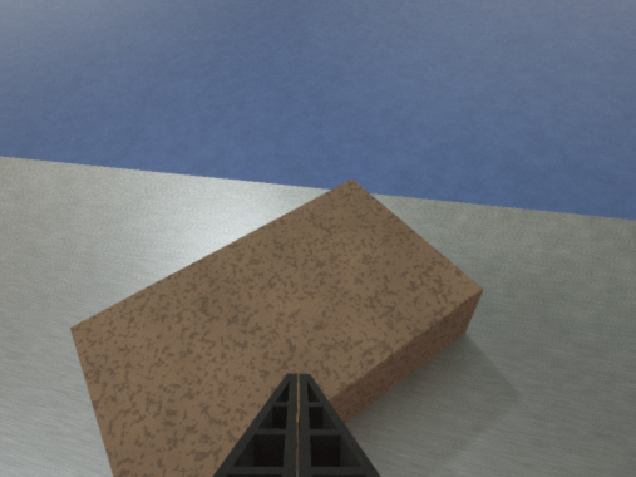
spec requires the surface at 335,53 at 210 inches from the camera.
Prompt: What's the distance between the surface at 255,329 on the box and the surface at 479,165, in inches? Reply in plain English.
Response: About 66 inches apart.

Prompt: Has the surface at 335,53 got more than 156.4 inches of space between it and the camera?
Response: no

